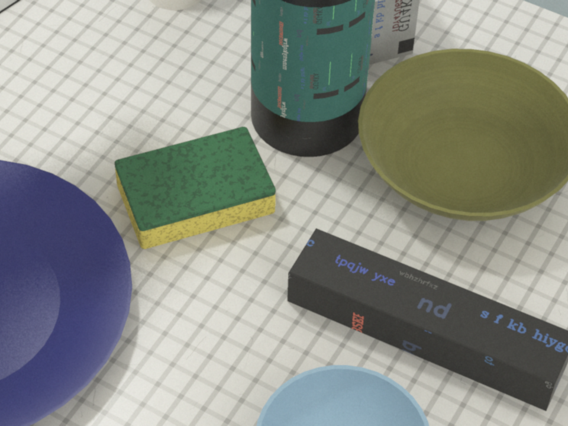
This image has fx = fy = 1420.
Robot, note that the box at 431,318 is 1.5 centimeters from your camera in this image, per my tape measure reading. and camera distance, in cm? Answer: About 94.5 centimeters, going by the photo. Is 1.5 centimeters a typo?
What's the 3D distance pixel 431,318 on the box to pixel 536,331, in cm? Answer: roughly 7 centimeters
